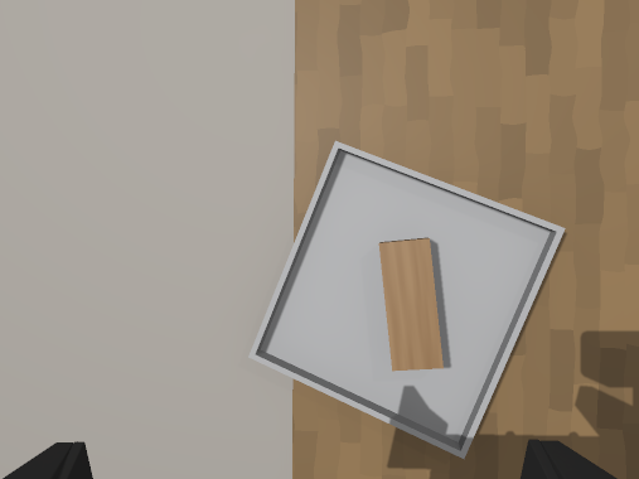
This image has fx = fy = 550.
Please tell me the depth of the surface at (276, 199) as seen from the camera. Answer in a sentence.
The surface at (276, 199) sits about 365 millimeters away.
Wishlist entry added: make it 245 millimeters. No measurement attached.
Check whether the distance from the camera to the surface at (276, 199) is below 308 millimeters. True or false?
false
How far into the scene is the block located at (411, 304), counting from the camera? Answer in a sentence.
The depth is 330 millimeters.
